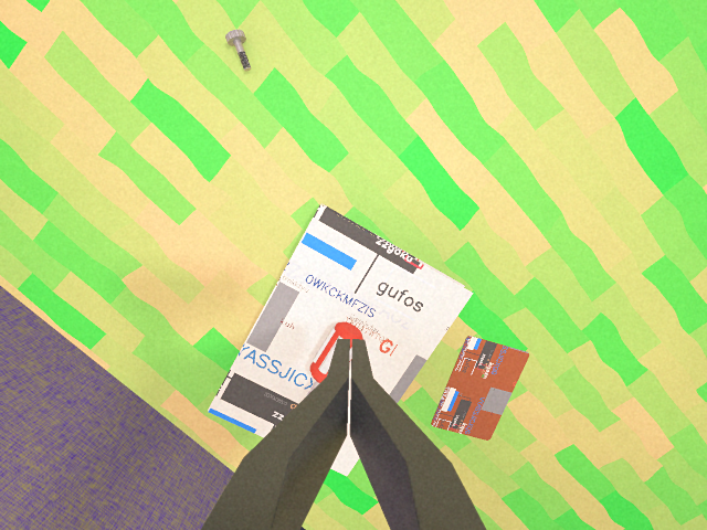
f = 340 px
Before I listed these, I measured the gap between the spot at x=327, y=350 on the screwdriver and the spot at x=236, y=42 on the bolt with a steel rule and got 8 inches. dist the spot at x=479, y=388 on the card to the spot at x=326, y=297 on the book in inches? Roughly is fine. 6 inches.
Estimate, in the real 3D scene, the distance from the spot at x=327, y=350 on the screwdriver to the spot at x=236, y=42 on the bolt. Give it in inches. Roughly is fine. 8 inches.
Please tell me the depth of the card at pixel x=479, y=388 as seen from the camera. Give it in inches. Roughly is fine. 11 inches.
